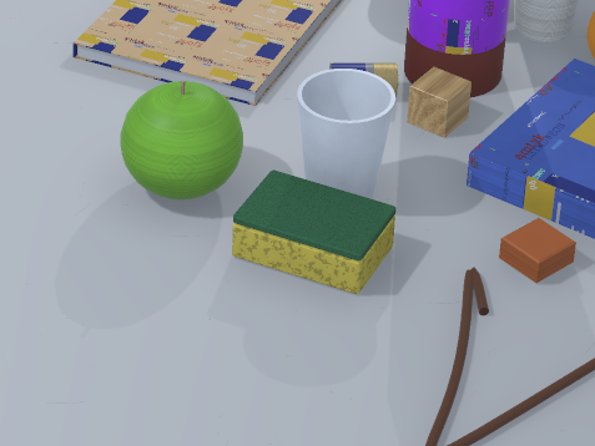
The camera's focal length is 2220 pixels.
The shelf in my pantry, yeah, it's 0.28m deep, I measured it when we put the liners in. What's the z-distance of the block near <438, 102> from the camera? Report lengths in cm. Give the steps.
Real size ~ 4.9 cm
Edge pixels: (409, 90), (468, 114)
Apparent size = sqrt((468 - 409)**2 + (114 - 90)**2) = 64 px
Depth = focal length * real size / apparent size = 2220 * 4.9 / 64 = 170.0 cm
